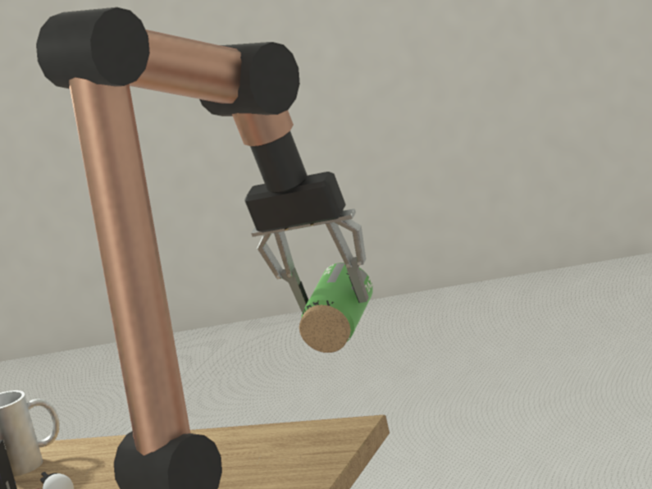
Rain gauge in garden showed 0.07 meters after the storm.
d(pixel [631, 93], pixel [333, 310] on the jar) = 3.59 meters
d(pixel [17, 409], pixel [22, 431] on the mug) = 0.03 meters
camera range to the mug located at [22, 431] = 2.6 meters
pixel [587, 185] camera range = 5.79 meters
